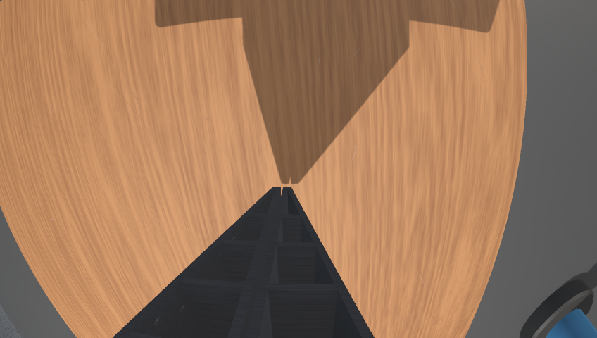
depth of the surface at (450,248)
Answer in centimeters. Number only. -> 15.5
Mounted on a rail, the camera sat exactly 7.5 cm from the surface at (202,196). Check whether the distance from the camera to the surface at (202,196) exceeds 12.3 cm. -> no
